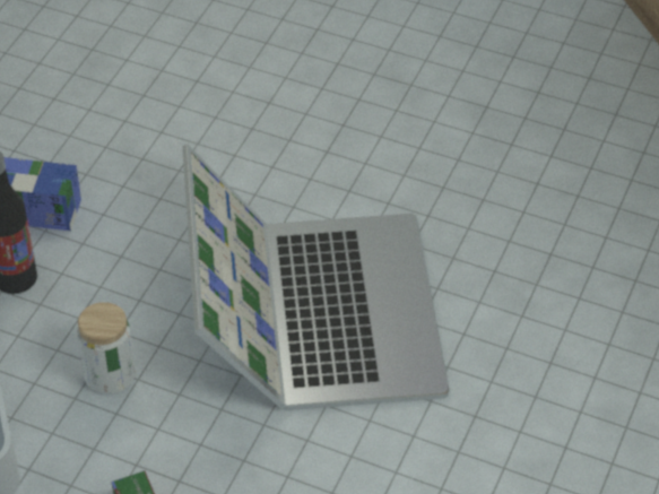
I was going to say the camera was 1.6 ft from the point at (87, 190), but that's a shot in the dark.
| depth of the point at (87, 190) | 8.1 ft. |
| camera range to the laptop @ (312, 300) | 7.6 ft. |
